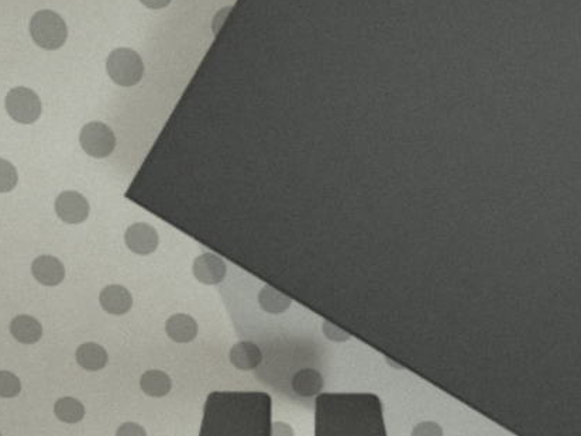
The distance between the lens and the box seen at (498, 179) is 6.9 cm.
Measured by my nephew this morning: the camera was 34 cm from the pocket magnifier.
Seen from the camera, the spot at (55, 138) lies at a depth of 8.9 cm.
